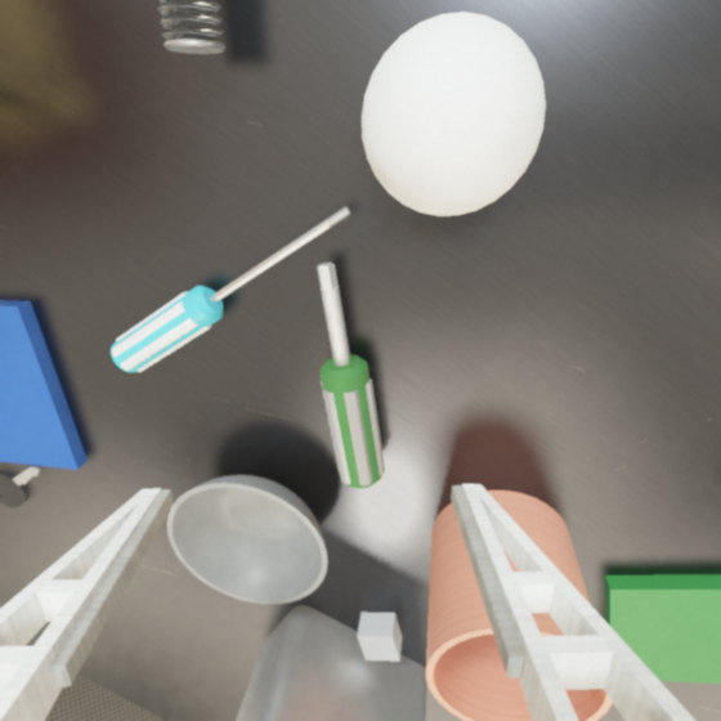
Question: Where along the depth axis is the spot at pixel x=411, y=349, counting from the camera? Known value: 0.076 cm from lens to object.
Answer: That 0.076 cm doesn't fit this picture. I'd estimate 21.7 cm.

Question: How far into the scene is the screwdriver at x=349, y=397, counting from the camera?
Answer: About 20.6 cm.

